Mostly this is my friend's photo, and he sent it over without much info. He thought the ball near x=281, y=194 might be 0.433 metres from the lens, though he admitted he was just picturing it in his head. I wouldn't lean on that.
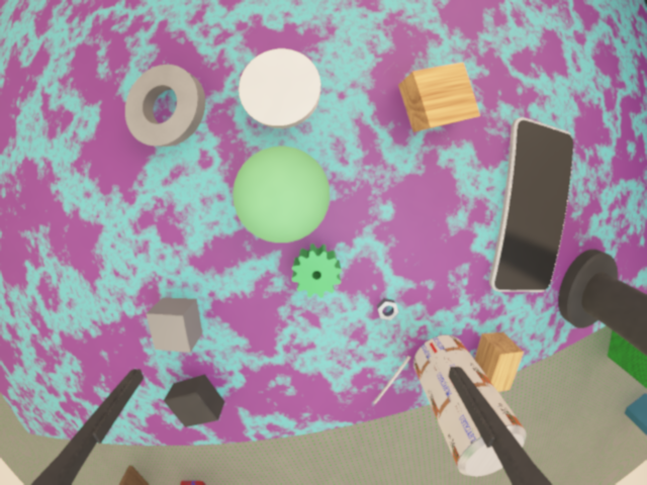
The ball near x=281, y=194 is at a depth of 0.186 metres.
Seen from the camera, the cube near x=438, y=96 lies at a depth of 0.196 metres.
